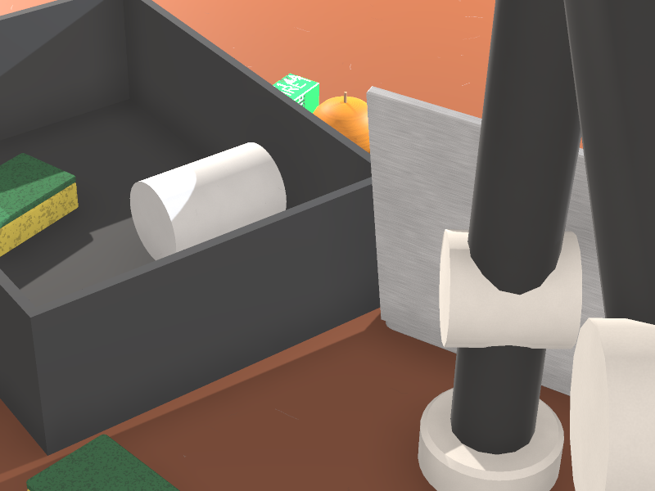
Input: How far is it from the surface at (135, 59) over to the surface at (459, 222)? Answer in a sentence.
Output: Between the surface at (135, 59) and the surface at (459, 222), the distance is 47.5 cm.
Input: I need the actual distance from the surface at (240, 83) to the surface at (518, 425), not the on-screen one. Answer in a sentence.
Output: Going straight from the surface at (240, 83) to the surface at (518, 425) covers 41.3 cm.
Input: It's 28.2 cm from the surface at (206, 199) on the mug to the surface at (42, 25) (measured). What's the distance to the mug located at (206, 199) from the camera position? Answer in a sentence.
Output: The mug located at (206, 199) sits 112.2 cm from the camera.
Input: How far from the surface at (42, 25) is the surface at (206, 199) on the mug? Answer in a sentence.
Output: Taking depth into account, the surface at (206, 199) on the mug and the surface at (42, 25) are 28.2 cm apart.
